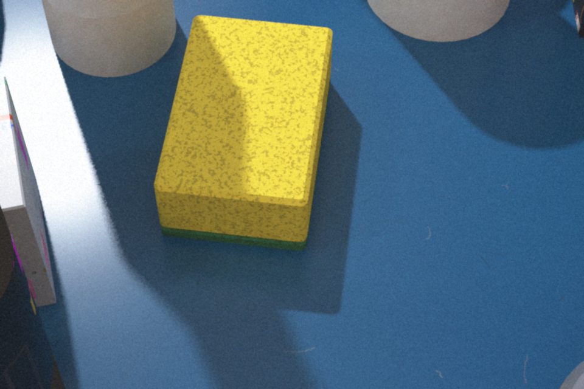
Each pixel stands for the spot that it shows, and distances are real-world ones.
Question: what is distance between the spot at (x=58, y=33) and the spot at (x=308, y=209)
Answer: 14.9 centimetres

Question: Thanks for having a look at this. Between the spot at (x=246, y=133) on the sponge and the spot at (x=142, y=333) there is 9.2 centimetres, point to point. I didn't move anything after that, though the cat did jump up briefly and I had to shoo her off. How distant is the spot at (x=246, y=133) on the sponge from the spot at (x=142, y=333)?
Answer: 9.2 centimetres

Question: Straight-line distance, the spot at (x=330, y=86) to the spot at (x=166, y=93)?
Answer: 7.5 centimetres

